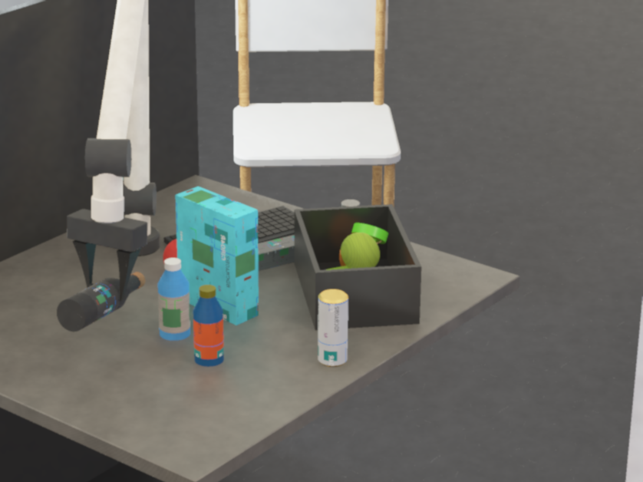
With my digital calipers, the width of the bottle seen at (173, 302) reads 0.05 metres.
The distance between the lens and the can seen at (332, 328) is 2.73 metres.
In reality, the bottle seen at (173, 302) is 0.05 metres wide.
